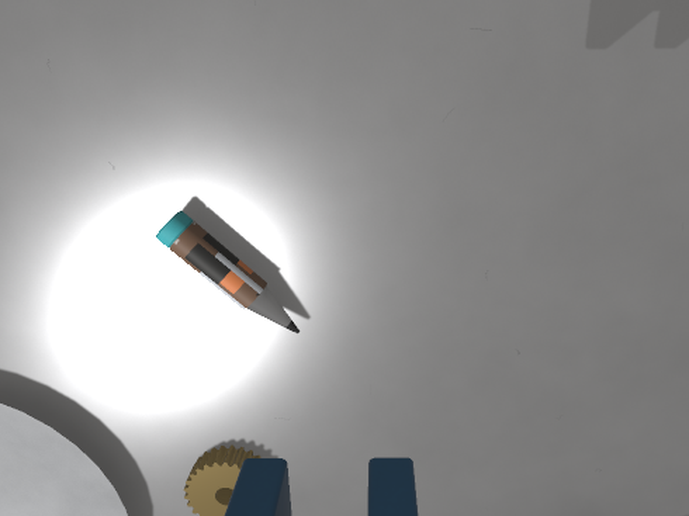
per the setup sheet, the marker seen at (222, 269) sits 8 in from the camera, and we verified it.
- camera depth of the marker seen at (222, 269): 8 in.
